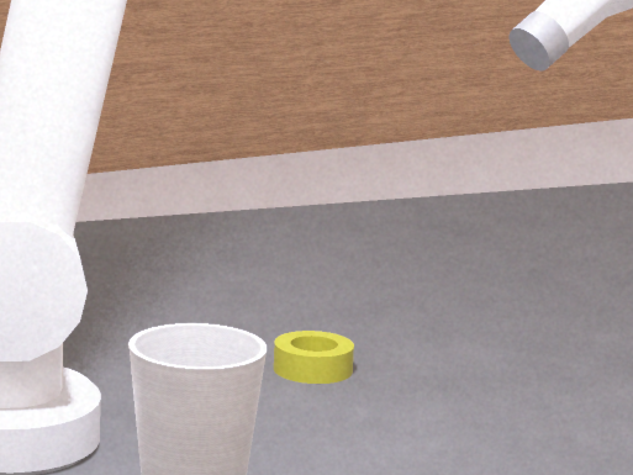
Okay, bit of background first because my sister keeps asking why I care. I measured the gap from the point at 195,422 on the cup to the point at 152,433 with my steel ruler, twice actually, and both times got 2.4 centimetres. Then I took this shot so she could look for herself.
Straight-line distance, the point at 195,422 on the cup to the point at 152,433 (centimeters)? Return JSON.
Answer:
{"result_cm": 2.4}
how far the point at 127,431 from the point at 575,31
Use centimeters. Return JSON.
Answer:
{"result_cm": 31.3}
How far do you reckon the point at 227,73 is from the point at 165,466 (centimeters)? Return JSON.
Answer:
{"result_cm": 384}
